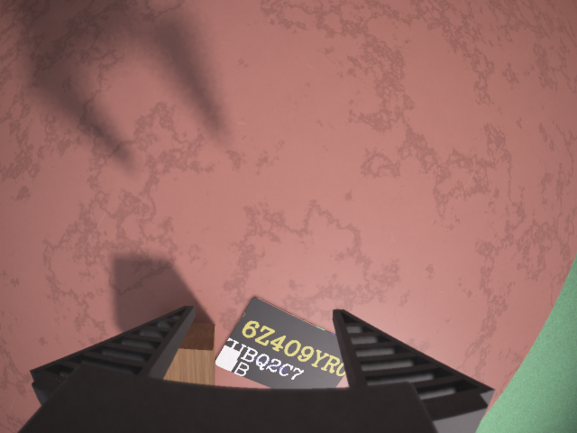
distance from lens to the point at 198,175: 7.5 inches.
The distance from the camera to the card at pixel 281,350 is 8.2 inches.
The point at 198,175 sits 7.5 inches from the camera.
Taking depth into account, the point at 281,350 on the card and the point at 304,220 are 3.7 inches apart.
